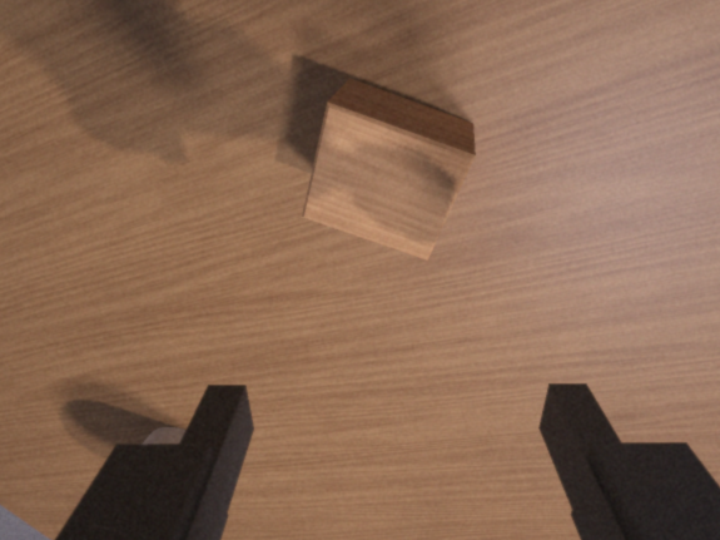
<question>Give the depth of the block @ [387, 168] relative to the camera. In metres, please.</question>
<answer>0.161 meters</answer>
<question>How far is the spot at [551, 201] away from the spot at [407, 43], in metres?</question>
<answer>0.092 meters</answer>
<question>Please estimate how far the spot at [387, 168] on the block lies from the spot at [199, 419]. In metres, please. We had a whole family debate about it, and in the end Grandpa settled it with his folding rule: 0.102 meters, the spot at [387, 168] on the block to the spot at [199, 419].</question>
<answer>0.102 meters</answer>
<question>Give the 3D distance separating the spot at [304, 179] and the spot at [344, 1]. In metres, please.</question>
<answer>0.077 meters</answer>
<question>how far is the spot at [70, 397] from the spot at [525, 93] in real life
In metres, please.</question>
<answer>0.391 meters</answer>
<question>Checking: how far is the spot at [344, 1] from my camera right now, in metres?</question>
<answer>0.168 meters</answer>
